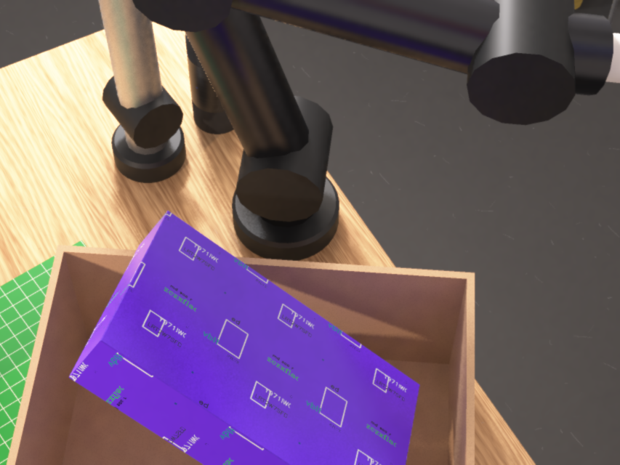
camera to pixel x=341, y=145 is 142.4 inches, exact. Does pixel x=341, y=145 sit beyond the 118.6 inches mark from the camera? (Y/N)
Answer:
Y.
